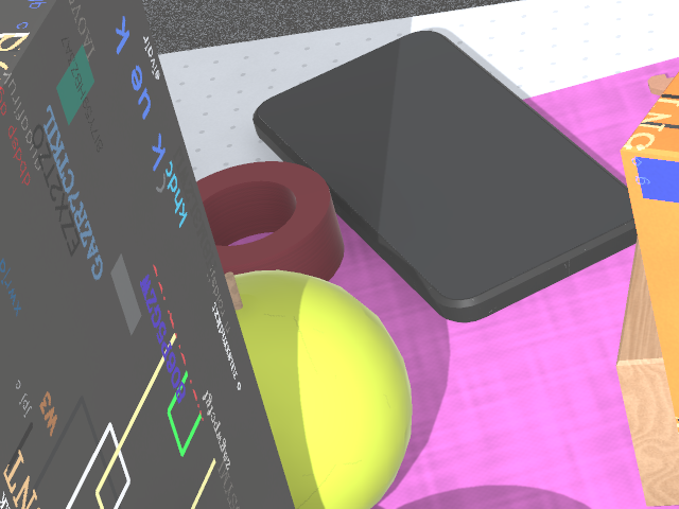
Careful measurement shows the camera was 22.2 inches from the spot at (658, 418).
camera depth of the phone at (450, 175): 26.4 inches.
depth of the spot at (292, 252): 25.5 inches.
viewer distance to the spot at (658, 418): 22.2 inches.
